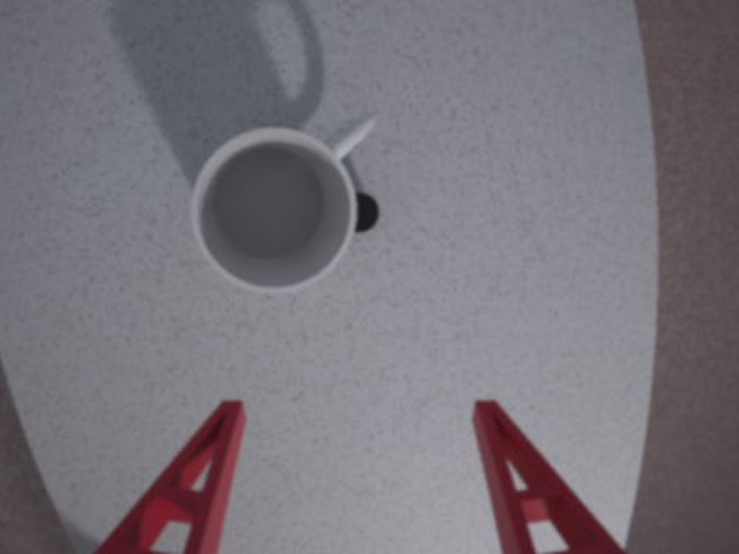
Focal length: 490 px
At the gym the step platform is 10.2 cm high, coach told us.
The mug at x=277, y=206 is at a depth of 30.3 cm.
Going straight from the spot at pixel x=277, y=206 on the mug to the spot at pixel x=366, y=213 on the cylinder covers 5.7 cm.
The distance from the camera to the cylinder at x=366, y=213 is 29.6 cm.
